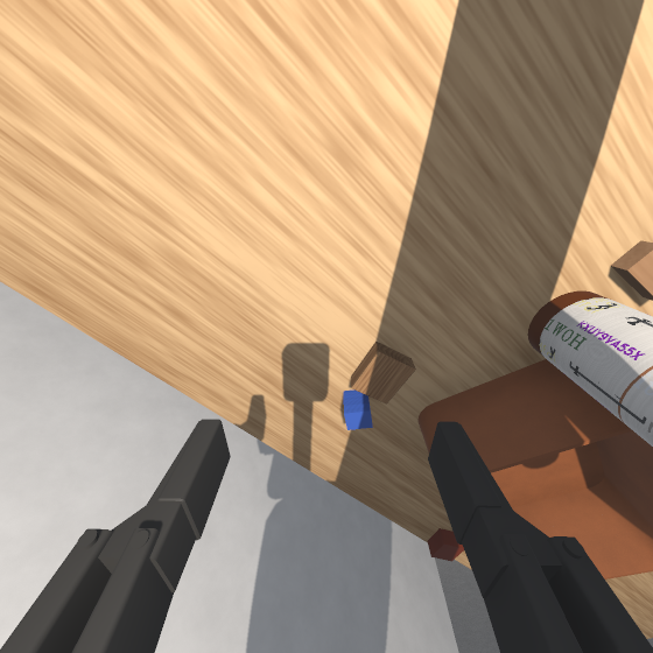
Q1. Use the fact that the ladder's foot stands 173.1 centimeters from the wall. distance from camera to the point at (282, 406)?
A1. Around 27.7 centimeters.

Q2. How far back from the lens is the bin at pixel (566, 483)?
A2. Around 30.7 centimeters.

